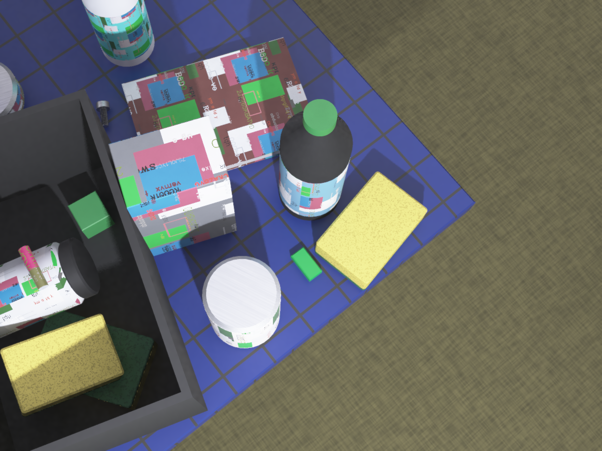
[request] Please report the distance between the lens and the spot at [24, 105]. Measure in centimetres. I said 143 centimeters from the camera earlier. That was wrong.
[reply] The camera sees the spot at [24, 105] at a depth of 92.4 cm.
